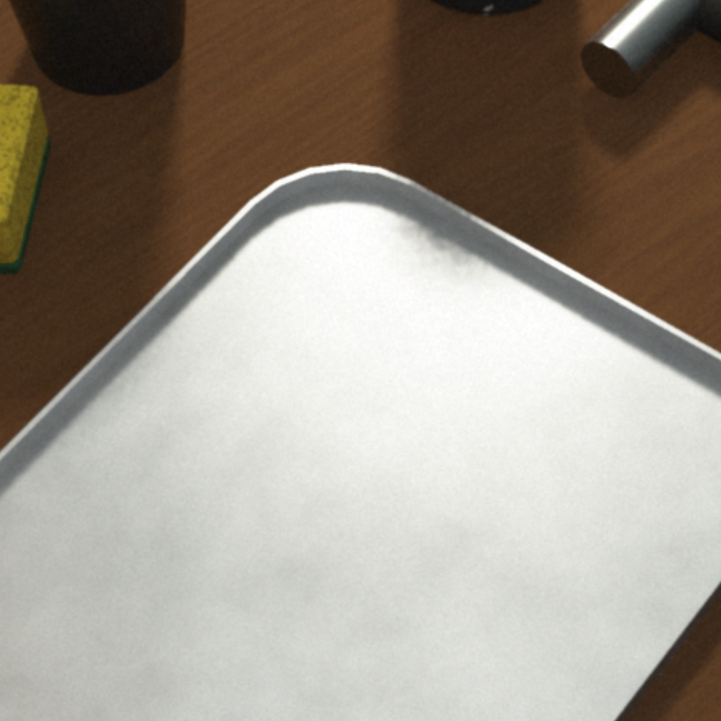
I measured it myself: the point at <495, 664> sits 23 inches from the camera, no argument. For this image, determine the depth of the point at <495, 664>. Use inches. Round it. 23 inches.
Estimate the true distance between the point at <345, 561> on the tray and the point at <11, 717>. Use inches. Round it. About 4 inches.
